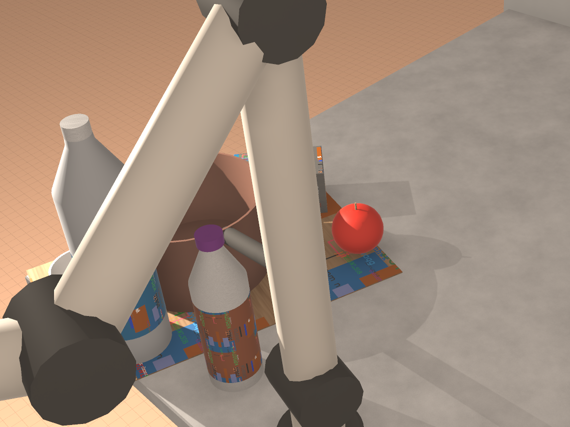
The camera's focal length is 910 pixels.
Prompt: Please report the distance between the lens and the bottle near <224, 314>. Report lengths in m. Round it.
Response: 0.96

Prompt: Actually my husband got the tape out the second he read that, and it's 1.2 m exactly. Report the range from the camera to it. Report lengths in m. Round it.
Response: 1.2

